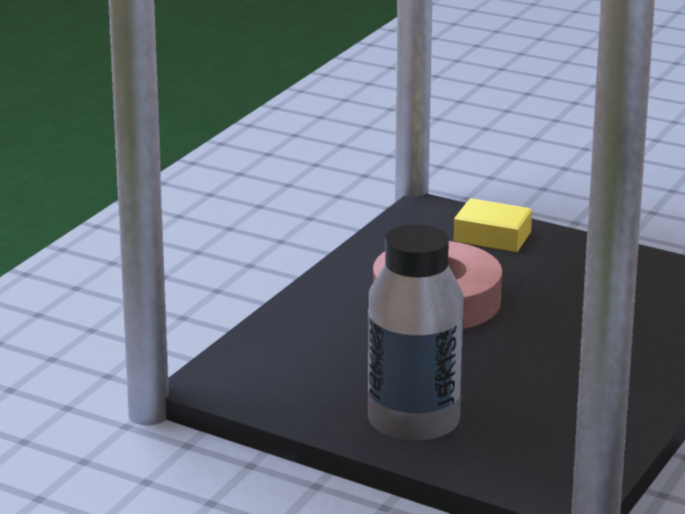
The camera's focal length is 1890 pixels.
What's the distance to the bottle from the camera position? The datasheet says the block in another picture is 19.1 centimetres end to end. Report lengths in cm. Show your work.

True size ≈ 10.4 cm
Opposite edges: (412, 440), (417, 225)
Size in pixels = √((417 − 412)² + (440 − 225)²) = 215 px
Depth = focal length × true size / size in pixels = 1890 × 10.4 / 215 = 91.4 cm
